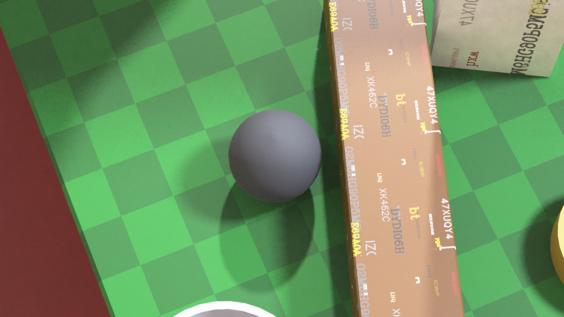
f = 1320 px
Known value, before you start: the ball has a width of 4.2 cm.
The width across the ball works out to 4.2 cm.
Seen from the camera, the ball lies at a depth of 58.2 cm.
